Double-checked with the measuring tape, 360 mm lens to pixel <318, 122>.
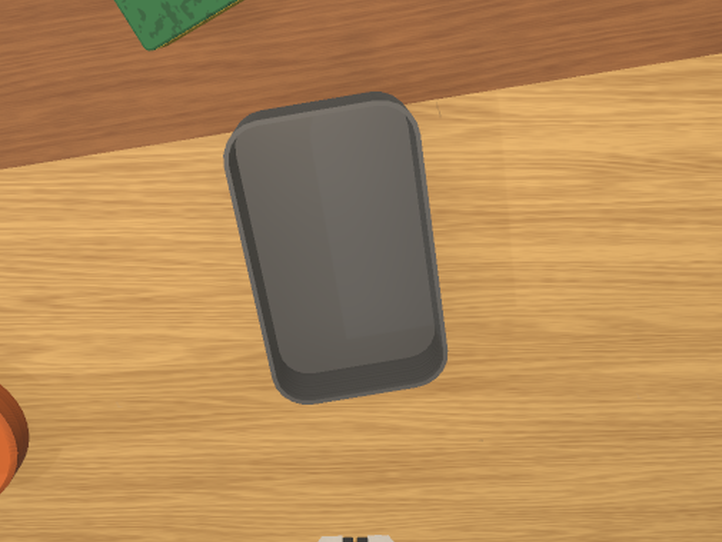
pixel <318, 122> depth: 360 mm.
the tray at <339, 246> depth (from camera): 385 mm.
